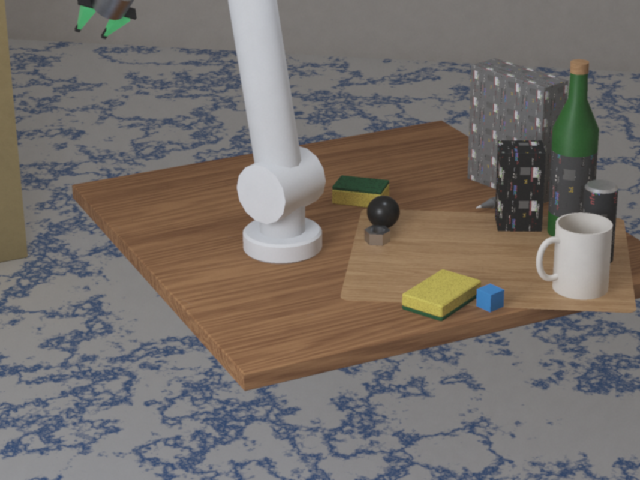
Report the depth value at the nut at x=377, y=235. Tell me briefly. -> The camera is 8.8 ft from the nut at x=377, y=235.
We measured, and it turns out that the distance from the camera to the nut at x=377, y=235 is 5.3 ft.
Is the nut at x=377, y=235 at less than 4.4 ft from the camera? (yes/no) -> No
